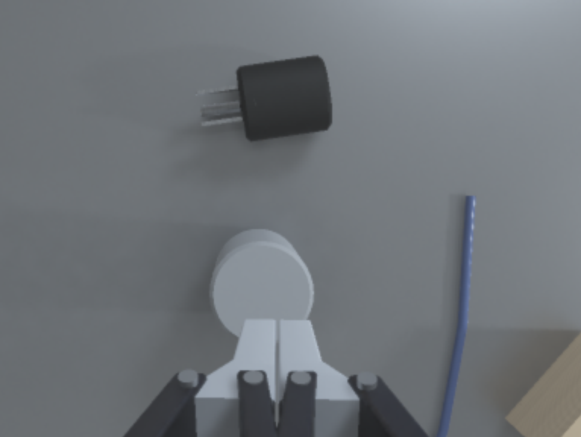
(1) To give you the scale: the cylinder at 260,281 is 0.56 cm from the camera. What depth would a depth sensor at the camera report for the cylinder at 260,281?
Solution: I think there's been a mix-up: it looks like 22.2 cm, not 0.56 cm.
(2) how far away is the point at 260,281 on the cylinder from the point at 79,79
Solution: about 12.1 cm
